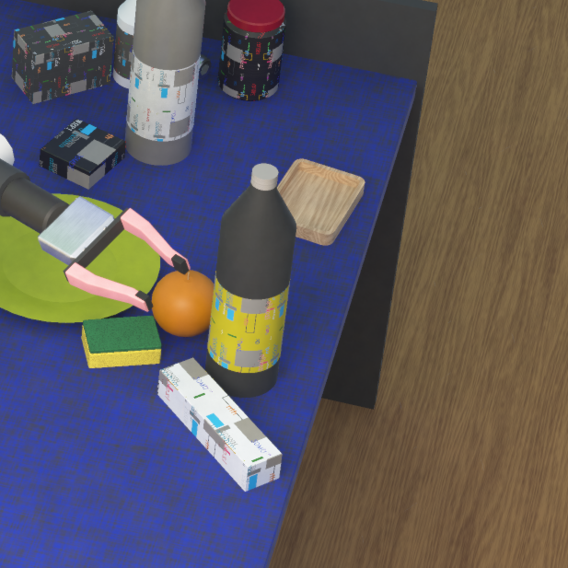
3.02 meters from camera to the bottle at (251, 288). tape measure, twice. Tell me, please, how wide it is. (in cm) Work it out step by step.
Depth = 302.0 cm (your figure)
Edges: (216, 276), (289, 285)
Apparent size = sqrt((289 - 216)^2 + (285 - 276)^2) = 74 px
Focal length: about 3150 px
True size = depth * apparent size / focal length = 302.0 * 74 / 3150 = 7.1 cm
